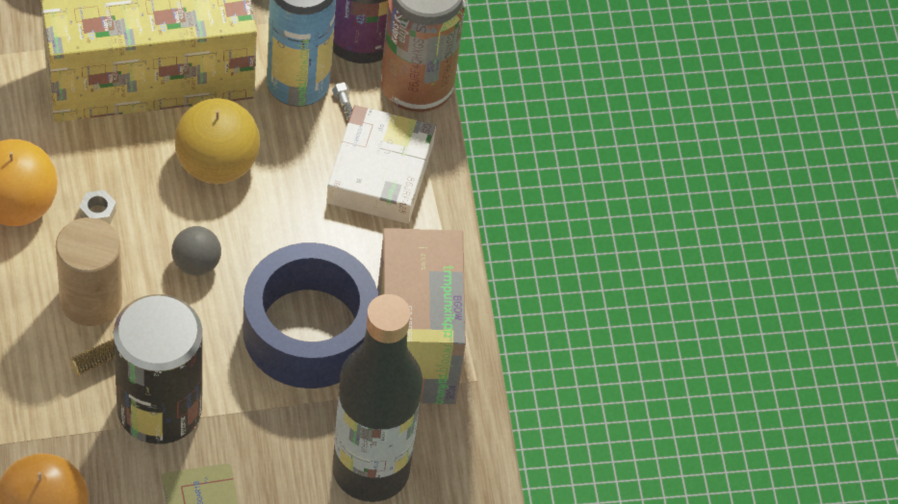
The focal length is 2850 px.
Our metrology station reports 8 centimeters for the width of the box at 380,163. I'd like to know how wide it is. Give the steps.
True size ≈ 8.0 cm (from the question)
Answer: 8.0 cm
